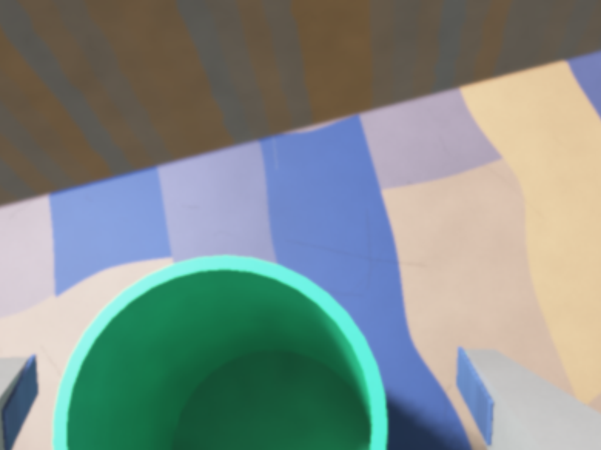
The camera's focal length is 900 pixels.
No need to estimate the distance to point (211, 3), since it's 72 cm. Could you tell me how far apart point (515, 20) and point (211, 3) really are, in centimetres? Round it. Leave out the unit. 32
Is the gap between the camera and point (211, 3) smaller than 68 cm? no
